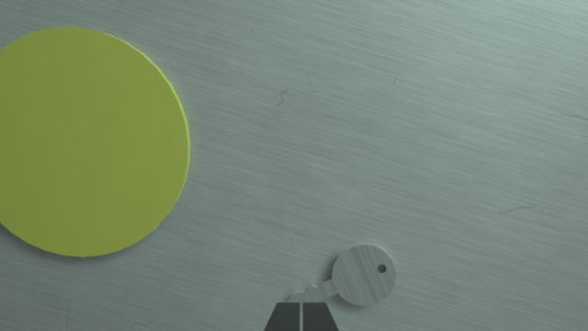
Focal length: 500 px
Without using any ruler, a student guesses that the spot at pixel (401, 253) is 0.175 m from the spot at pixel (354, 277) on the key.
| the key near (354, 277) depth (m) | 0.211 |
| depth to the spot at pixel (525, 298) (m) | 0.213 |
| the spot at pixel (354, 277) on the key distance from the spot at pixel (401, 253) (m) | 0.022 |
